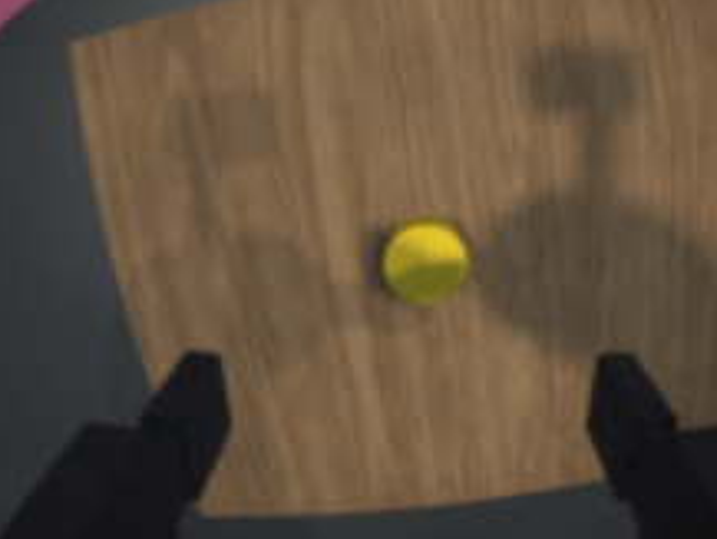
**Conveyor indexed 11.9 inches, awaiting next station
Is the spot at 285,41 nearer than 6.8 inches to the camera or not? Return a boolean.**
False

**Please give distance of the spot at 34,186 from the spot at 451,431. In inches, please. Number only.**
10.4

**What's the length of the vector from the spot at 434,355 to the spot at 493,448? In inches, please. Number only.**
2.7

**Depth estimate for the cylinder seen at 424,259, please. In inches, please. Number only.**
9.5

